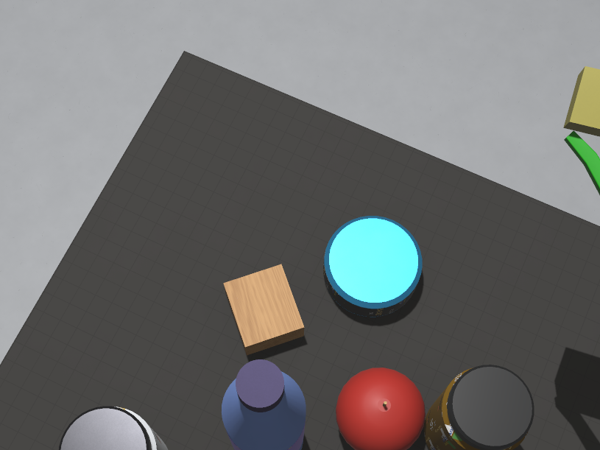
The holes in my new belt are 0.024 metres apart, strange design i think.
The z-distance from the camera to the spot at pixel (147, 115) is 0.901 metres.
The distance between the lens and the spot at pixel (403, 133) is 1.859 metres.
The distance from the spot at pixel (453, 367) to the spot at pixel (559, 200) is 1.072 metres.
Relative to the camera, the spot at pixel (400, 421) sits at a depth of 0.737 metres.
